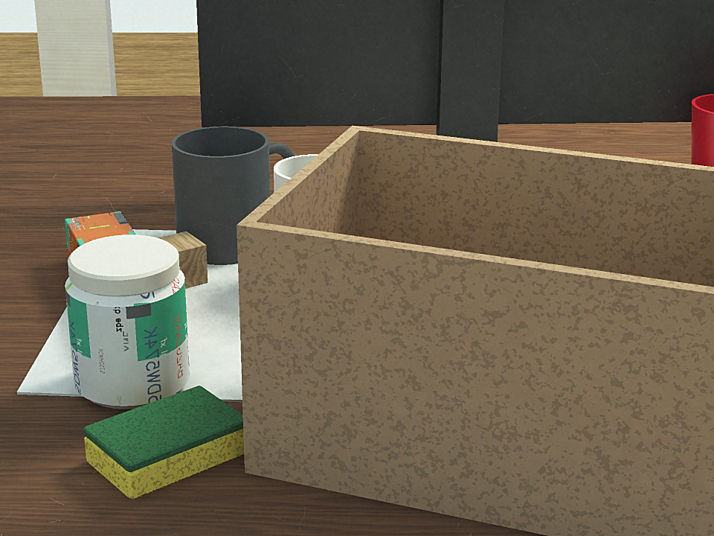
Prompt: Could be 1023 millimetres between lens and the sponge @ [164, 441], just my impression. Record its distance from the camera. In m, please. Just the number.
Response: 0.834

